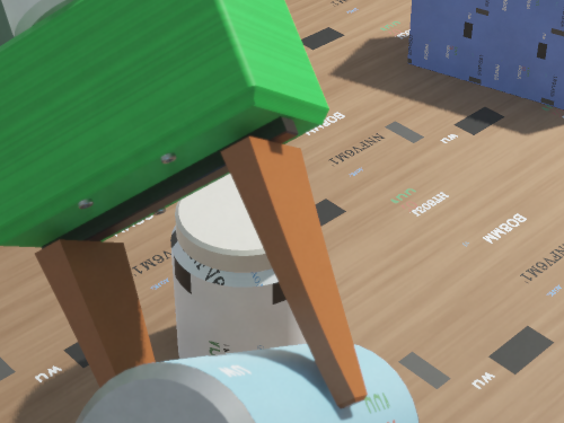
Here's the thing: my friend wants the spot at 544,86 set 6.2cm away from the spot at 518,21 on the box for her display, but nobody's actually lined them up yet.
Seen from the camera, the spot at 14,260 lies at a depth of 74.3cm.
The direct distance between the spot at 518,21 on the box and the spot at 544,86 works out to 5.6cm.
